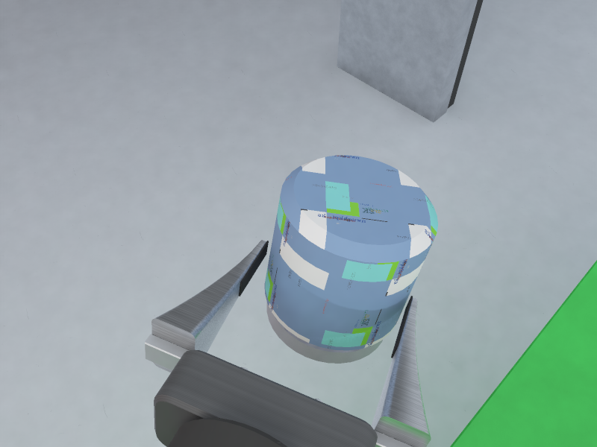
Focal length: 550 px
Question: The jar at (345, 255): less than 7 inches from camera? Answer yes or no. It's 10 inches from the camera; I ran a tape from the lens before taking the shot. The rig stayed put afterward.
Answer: No

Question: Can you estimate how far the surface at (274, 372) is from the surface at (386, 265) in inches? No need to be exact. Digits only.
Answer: 44

